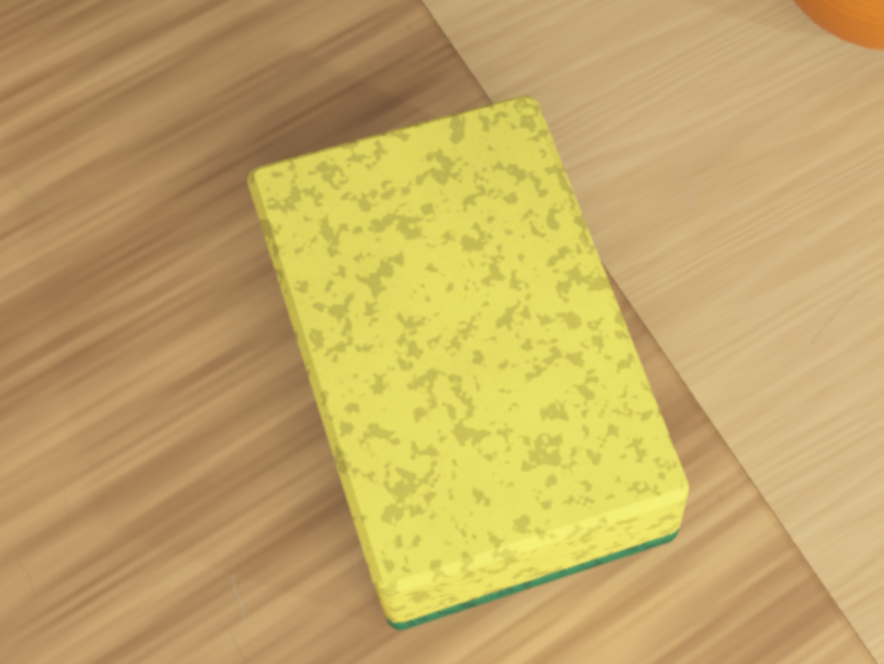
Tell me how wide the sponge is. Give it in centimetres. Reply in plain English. Something like 7cm.
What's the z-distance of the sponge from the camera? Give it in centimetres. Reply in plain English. 35.4cm from the camera.
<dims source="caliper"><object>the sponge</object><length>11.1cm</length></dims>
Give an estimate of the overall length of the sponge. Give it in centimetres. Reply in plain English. It's 11.1cm long.
